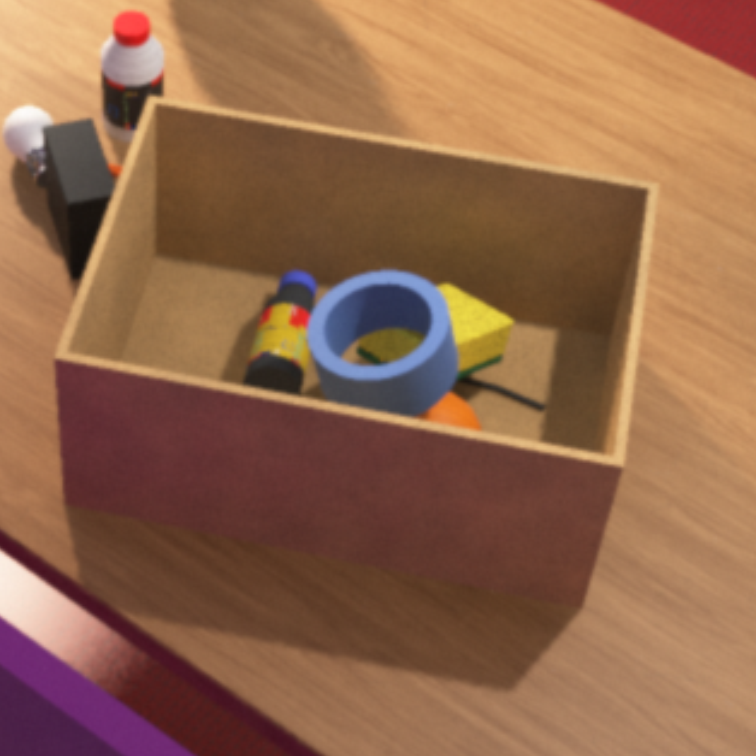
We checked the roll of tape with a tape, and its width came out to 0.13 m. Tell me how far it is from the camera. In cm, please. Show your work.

Actual size ≈ 13.0 cm (given)
Edge pixels: (313, 362), (451, 331)
Size in the image = √((451 - 313)² + (362 - 331)²) = 141 px
Focal length ≈ 2050 px
Distance from the camera = focal length · actual size / size in the image = 2050 · 13.0 / 141 = 189.0 cm
